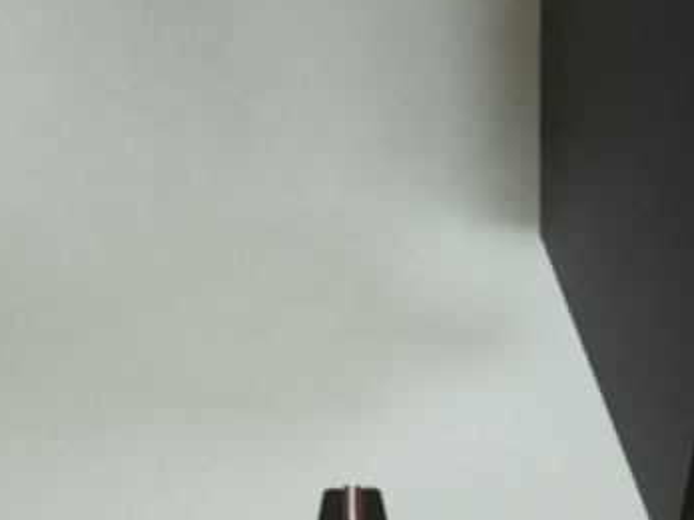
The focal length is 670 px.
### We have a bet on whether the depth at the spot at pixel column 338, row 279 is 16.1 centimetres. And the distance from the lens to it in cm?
12.7

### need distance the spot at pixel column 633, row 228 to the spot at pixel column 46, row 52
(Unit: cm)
8.6

